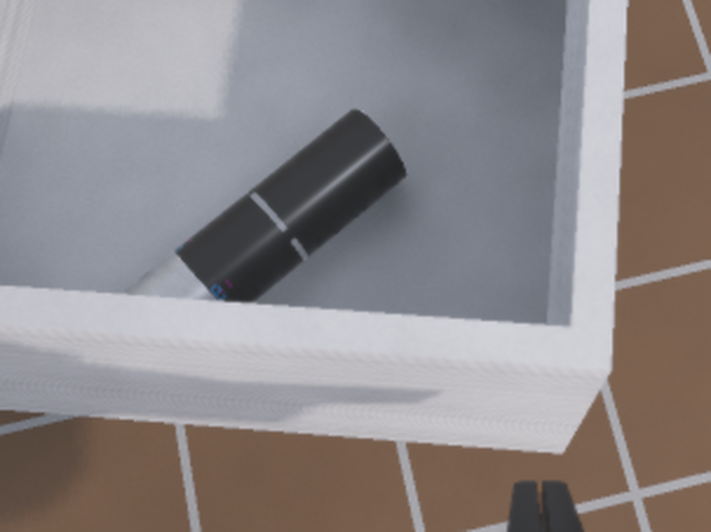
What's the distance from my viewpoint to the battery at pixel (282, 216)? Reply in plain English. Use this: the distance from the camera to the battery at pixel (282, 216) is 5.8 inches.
5.8 inches, going by the figure you gave.
